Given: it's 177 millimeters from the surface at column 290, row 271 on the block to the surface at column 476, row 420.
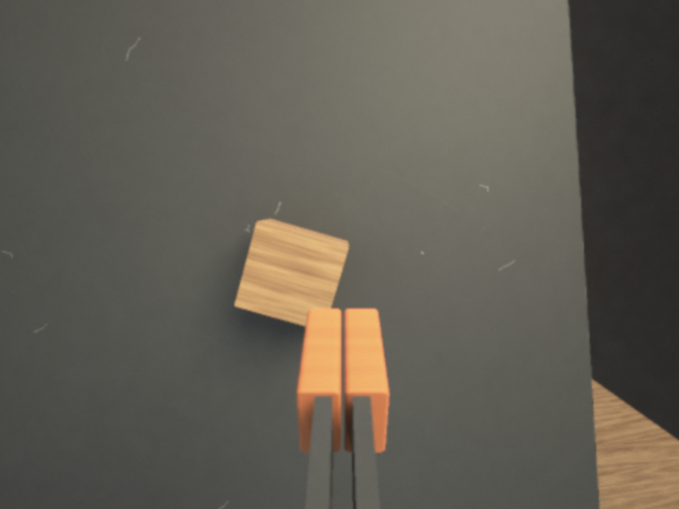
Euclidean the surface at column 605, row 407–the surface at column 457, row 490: 1287 millimeters.
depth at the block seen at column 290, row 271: 226 millimeters.
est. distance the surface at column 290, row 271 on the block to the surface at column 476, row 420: 177 millimeters.
